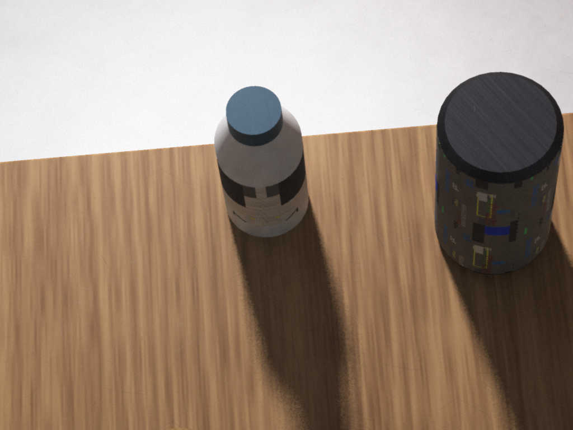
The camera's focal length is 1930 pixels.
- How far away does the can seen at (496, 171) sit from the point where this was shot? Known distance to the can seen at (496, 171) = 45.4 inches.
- 45.4 inches
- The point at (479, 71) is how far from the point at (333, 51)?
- 7.8 inches
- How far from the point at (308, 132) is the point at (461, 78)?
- 8.6 inches
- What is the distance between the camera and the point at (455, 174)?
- 46.1 inches
